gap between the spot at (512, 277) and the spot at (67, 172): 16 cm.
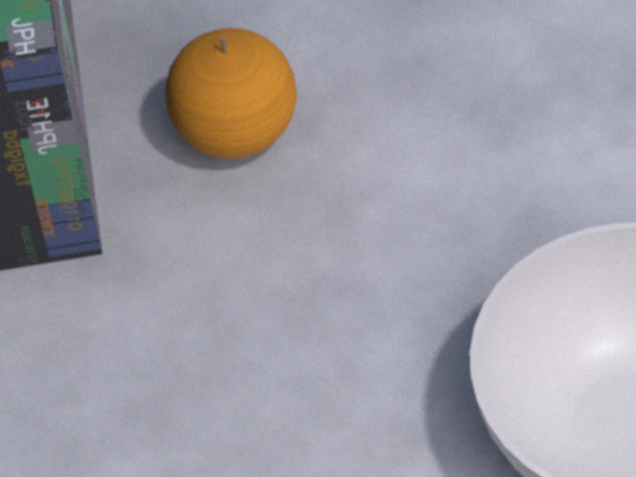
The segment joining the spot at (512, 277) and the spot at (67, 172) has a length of 16 cm.
